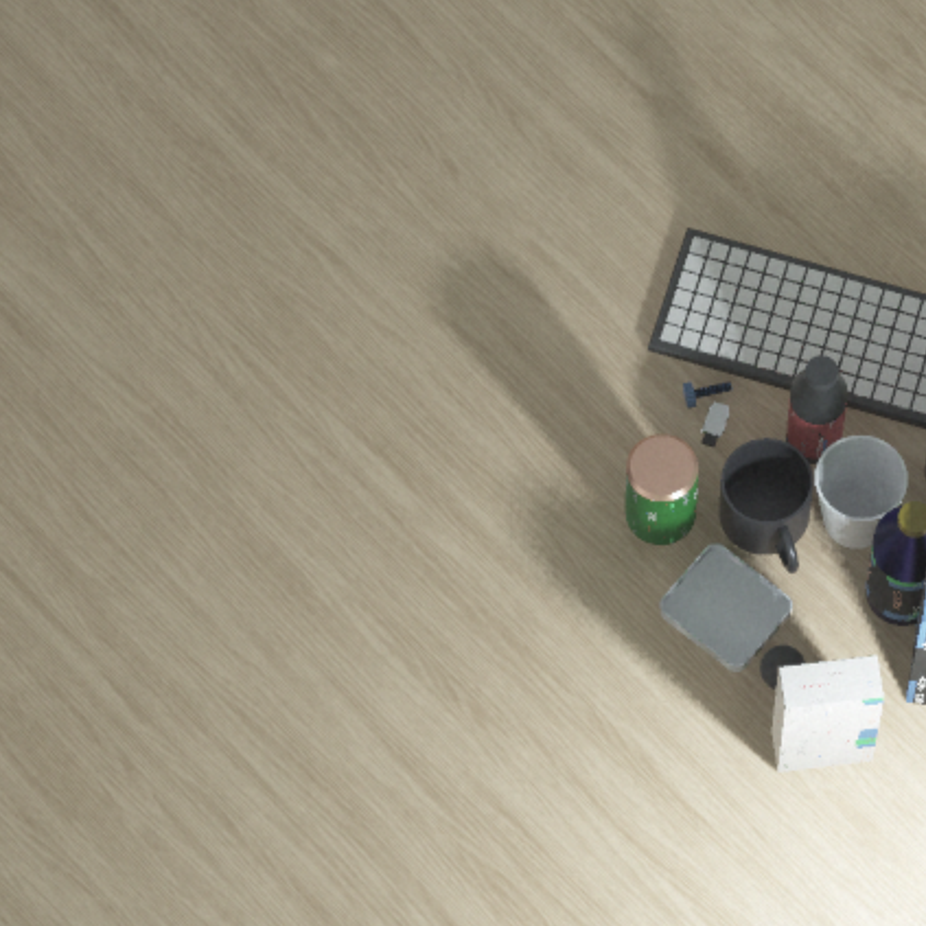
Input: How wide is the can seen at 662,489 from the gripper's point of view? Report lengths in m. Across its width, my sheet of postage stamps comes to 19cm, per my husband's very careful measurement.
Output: The can seen at 662,489: about 0.06 meters.
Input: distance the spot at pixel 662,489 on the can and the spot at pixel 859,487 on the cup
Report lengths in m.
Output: About 0.22 meters, straight-line.
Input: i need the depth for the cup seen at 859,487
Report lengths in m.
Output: Its depth is about 4.14 meters.
